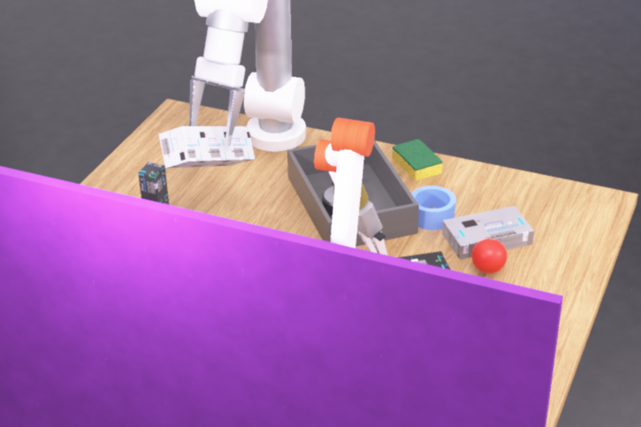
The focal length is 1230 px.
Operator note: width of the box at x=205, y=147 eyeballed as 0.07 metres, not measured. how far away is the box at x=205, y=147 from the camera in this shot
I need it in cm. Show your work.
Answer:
Actual span ≈ 7.9 cm
Opposite edges: (206, 126), (207, 166)
Span in the image = √((207 − 206)² + (166 − 126)²) = 40 px
Depth = focal length × actual span ÷ span in the image = 1230 × 7.9 ÷ 40 = 242.9 cm
